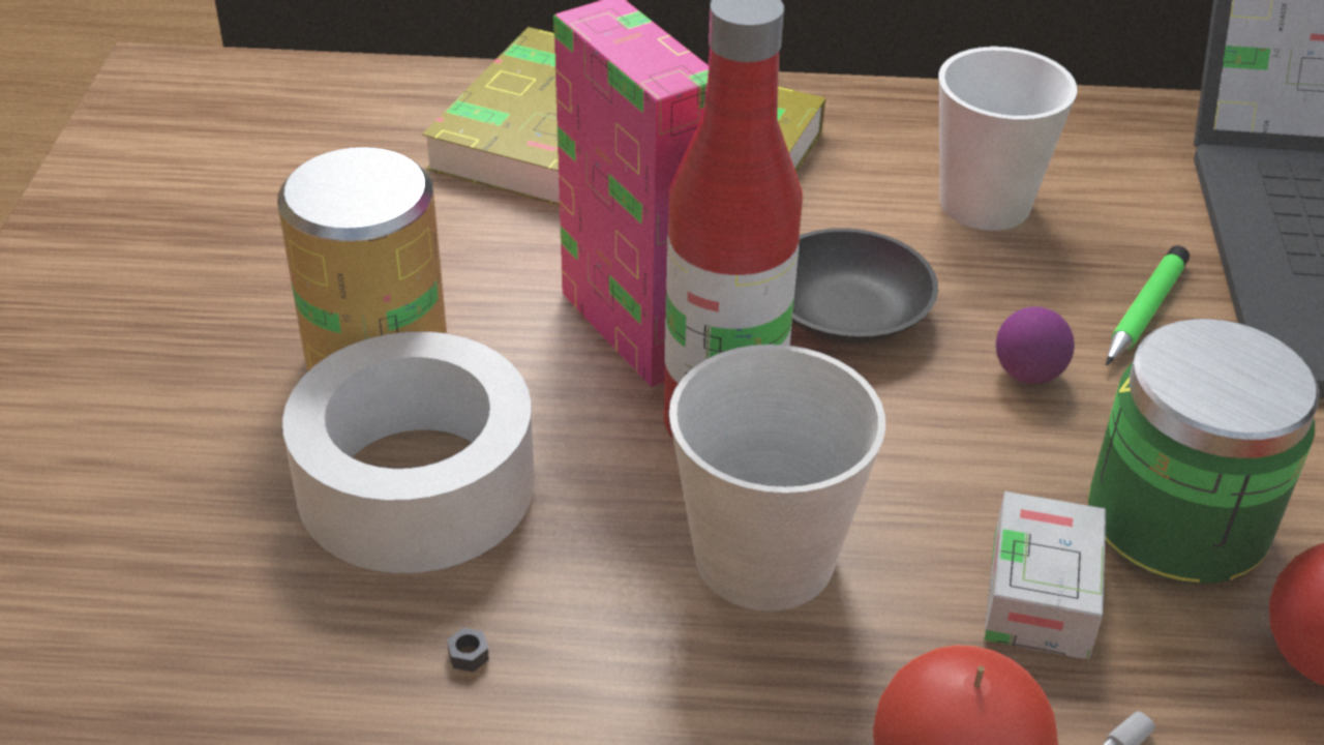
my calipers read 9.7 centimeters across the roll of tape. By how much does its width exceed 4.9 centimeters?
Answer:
4.8 centimeters
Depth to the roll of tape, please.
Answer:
61.9 centimeters
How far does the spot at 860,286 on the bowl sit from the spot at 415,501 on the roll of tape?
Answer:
27.2 centimeters
